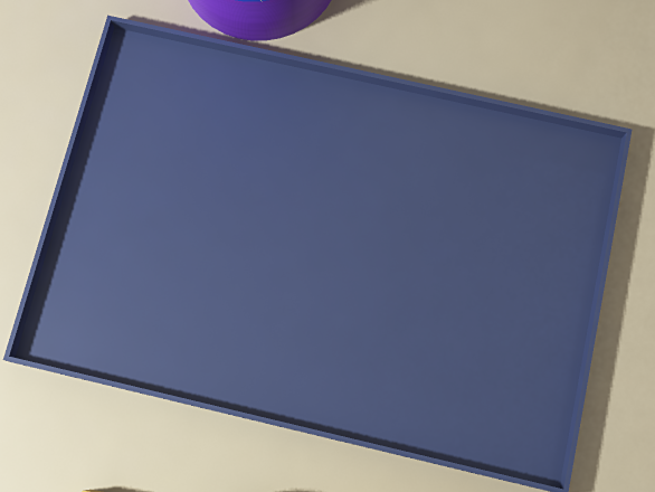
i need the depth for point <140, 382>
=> 417 millimeters
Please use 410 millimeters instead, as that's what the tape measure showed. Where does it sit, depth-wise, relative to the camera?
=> 410 millimeters
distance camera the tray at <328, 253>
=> 421 millimeters
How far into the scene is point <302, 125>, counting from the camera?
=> 433 millimeters
